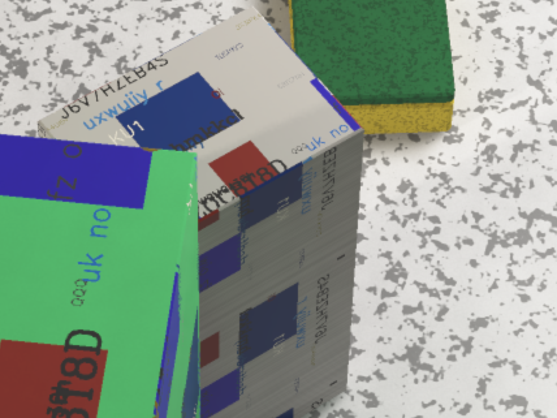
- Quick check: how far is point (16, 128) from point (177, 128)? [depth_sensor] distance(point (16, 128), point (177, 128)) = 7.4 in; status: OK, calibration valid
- 7.4 in
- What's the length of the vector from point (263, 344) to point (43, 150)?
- 5.9 in
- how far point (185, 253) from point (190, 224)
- 0.4 in
